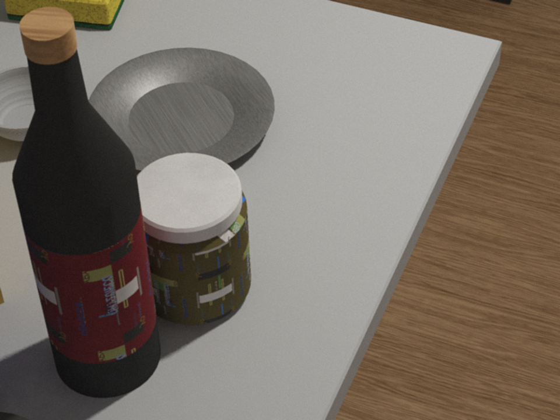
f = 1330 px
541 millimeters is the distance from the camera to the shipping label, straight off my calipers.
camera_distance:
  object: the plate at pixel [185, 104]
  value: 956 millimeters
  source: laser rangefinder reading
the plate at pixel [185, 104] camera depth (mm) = 956
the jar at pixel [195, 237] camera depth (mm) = 762
